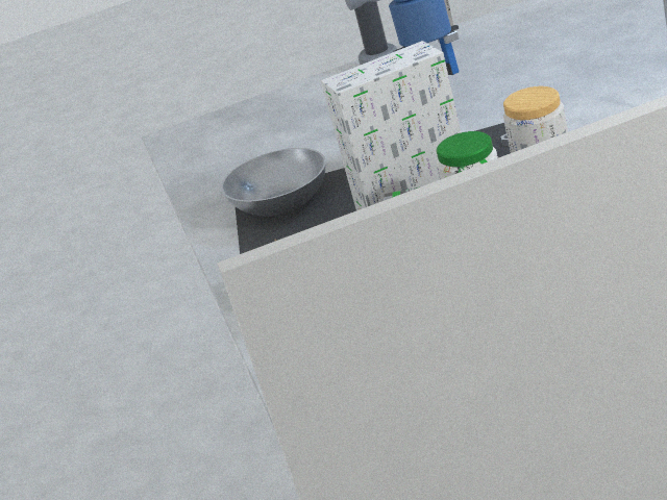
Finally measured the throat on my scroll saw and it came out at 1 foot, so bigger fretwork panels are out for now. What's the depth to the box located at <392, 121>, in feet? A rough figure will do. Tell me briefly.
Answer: Close to 5 feet.
